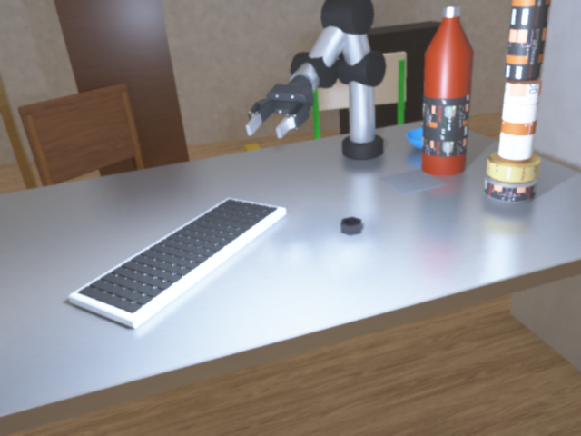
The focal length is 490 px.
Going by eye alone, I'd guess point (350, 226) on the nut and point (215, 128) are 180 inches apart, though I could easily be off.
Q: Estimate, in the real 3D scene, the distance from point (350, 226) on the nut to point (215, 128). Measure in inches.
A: Approximately 136.2 inches.
